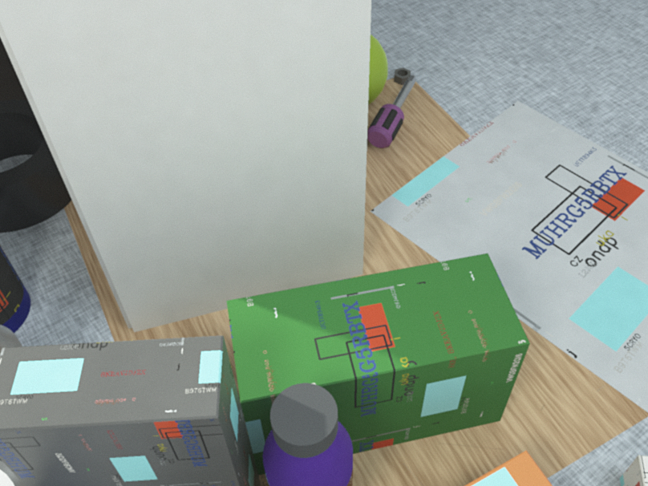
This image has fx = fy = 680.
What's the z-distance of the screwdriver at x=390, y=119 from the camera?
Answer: Estimated at 24 in.
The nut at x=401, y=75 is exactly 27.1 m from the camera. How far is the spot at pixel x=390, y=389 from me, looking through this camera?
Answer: 14.9 in or so.
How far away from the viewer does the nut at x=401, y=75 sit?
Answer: 27.1 m can't be right. It looks like about 27.1 in.
